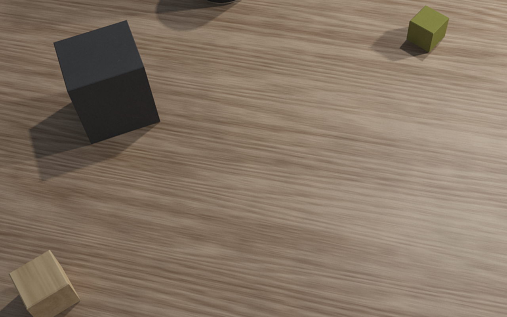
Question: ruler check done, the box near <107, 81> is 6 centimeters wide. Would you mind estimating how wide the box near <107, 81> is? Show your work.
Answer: Actual size = 6.0 cm (your figure)
Answer: 6.0 cm
